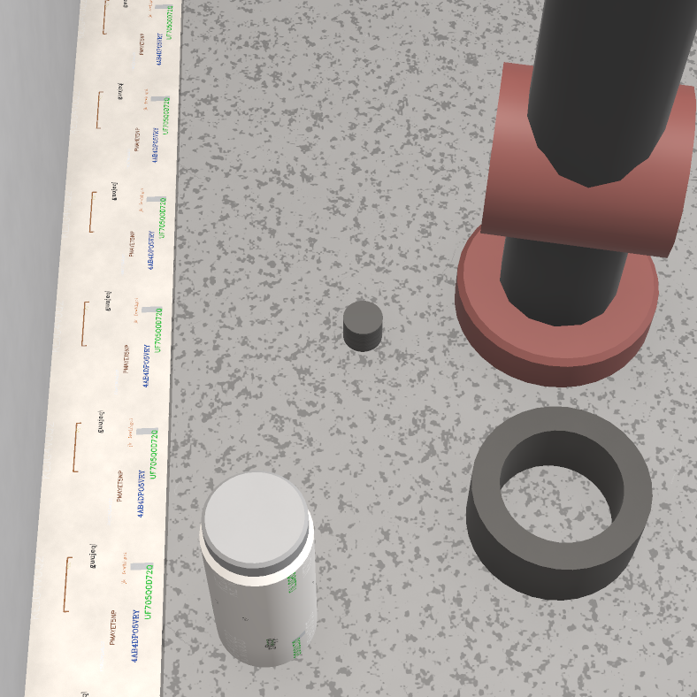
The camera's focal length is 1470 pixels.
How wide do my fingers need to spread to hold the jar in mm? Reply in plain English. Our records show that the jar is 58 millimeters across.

The span of the jar from edge to edge is 58 millimeters.

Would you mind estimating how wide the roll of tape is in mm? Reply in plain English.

Measured across, the roll of tape comes to 109 millimeters.

